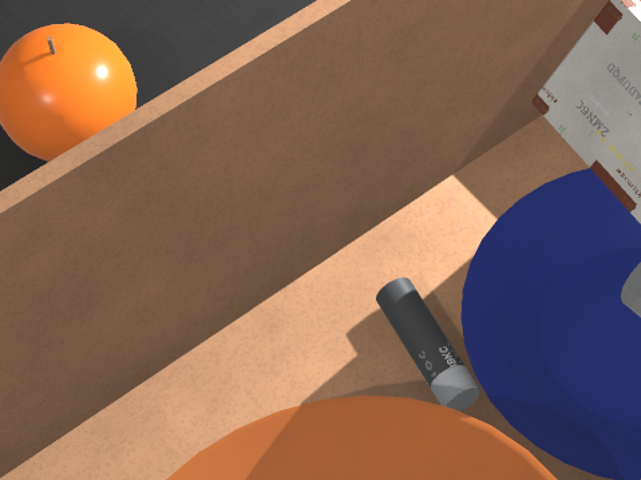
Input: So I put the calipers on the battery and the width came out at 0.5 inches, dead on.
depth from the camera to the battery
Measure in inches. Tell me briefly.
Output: 21.4 inches from the camera.
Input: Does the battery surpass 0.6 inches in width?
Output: No
